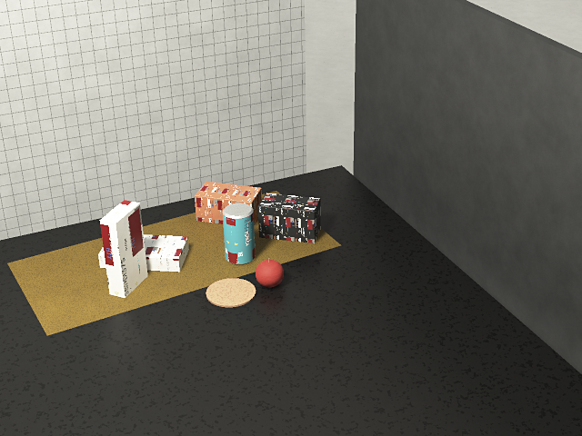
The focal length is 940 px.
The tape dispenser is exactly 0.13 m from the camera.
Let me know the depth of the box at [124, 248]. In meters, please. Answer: 1.9
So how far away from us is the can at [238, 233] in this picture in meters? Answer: 2
